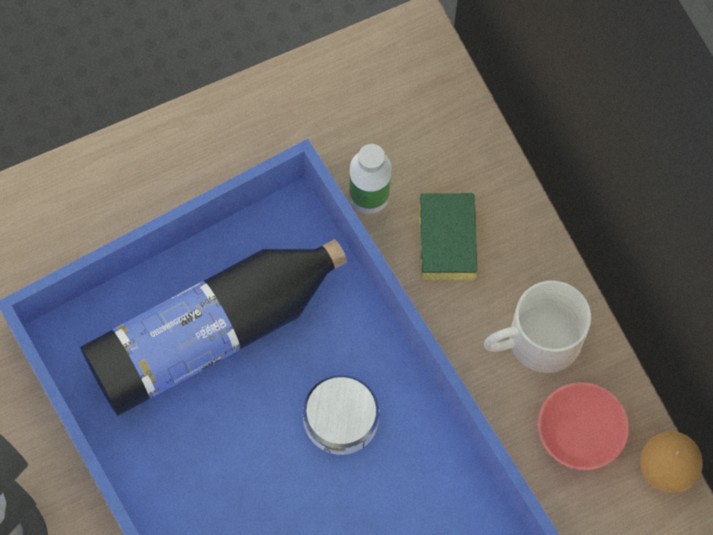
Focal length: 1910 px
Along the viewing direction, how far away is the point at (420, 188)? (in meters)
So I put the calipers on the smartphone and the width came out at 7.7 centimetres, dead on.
roughly 2.27 metres
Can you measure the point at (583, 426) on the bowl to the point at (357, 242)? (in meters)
roughly 0.33 metres
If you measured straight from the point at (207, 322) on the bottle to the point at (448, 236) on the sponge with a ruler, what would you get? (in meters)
roughly 0.31 metres
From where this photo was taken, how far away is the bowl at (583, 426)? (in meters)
roughly 2.16 metres
